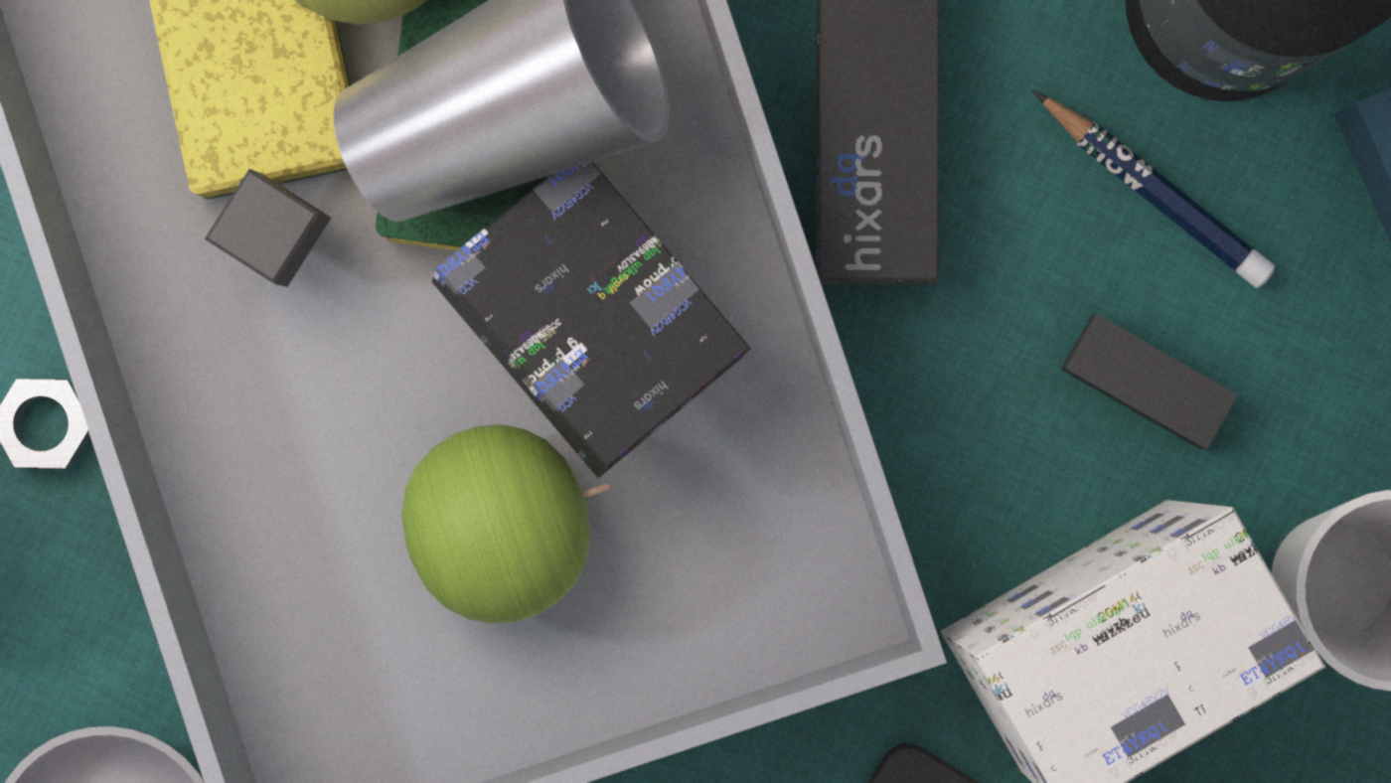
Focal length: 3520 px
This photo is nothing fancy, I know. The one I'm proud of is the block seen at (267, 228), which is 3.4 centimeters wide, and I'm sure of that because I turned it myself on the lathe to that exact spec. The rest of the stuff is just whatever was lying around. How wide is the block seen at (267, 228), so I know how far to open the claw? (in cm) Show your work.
Real size ≈ 3.4 cm (given)
There's nothing to calculate: the width is 3.4 cm.
